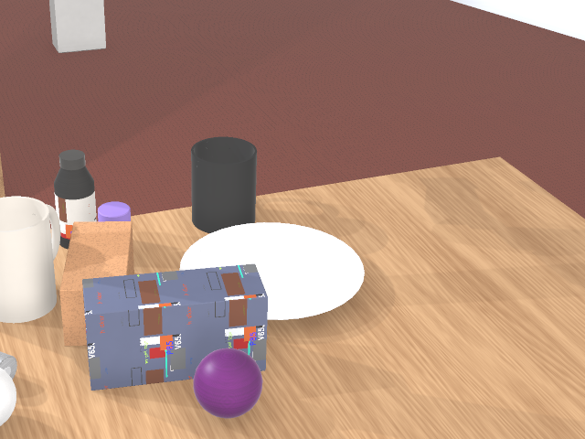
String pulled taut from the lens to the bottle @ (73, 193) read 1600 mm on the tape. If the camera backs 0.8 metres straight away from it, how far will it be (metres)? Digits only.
2.4

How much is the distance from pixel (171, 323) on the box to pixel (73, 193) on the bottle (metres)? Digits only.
0.388

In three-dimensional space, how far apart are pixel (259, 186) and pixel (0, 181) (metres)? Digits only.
0.999

